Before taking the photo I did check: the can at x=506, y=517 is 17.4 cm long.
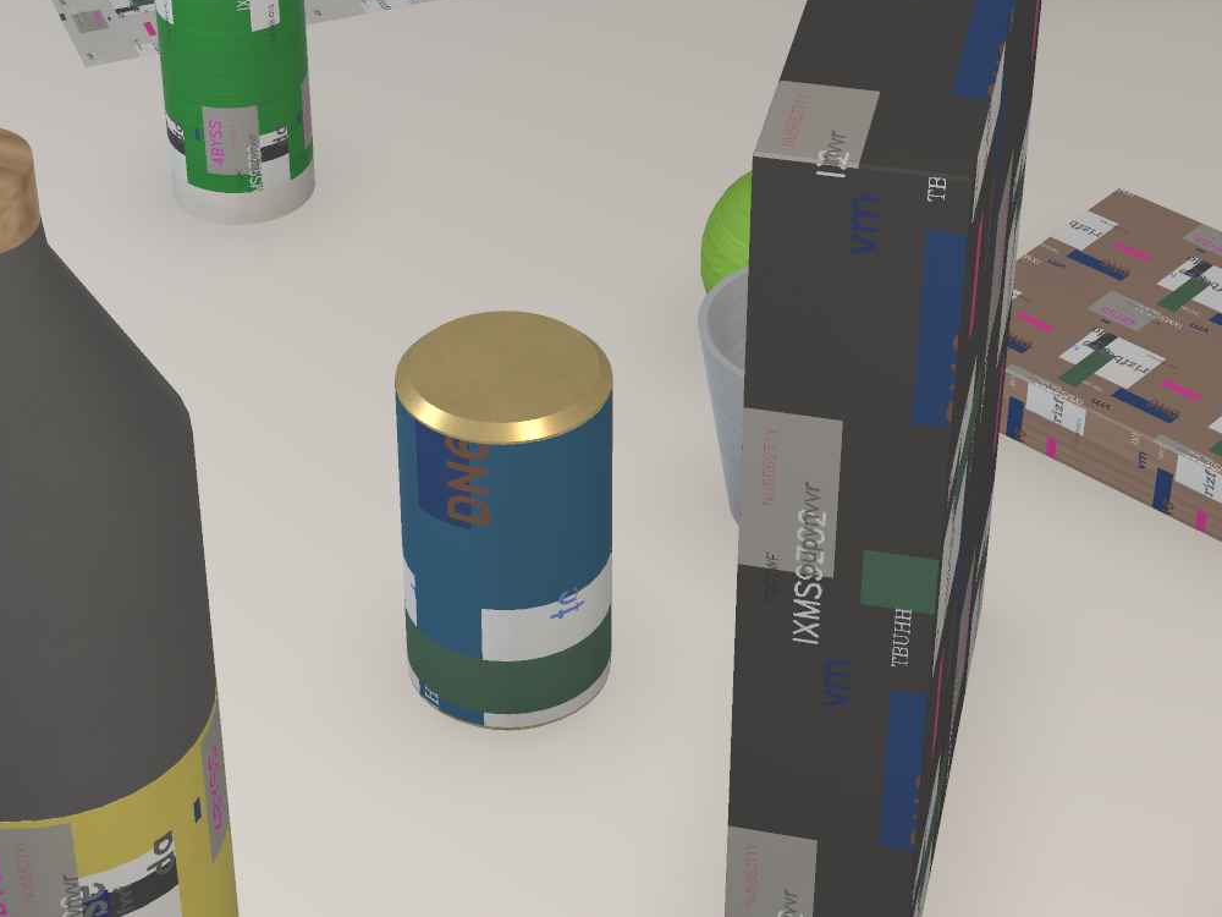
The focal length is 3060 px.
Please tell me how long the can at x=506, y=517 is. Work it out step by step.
Real size: about 17.4 cm (from the question)
There's nothing to calculate: the length is 17.4 cm.
